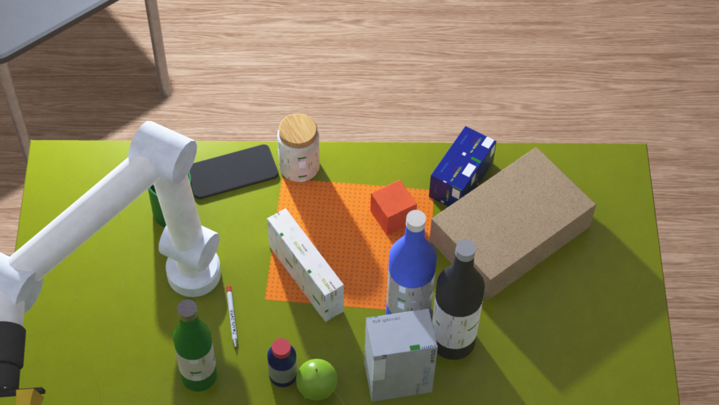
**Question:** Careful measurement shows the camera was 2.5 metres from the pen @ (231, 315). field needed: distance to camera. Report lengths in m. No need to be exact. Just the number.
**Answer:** 2.5

